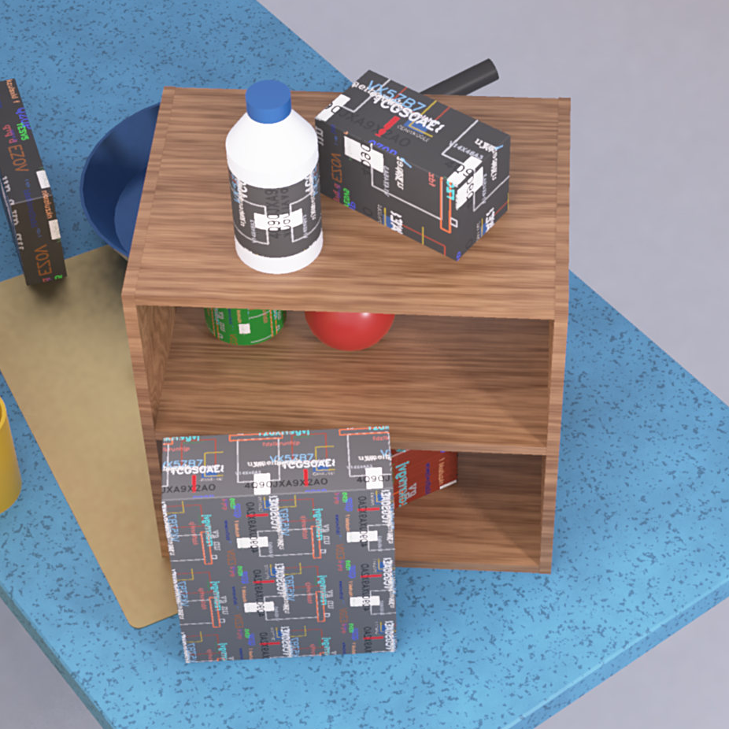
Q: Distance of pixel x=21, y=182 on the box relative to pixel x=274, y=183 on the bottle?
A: 0.49 meters.
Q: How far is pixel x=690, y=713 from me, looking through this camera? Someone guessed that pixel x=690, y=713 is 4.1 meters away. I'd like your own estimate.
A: 2.31 meters.
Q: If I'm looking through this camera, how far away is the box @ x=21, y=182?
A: 1.86 meters.
